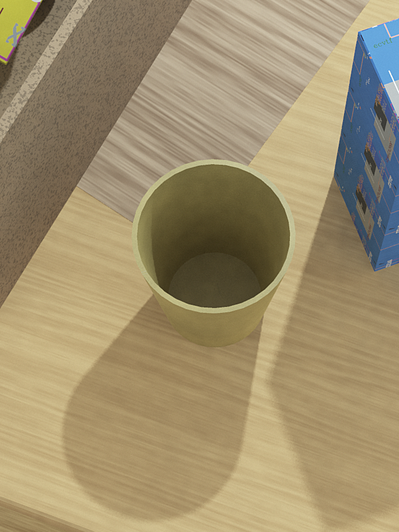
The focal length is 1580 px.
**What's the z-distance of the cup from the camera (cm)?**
I'd estimate 98.7 centimeters.

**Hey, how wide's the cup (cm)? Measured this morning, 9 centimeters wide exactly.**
9 centimeters, as you mentioned.

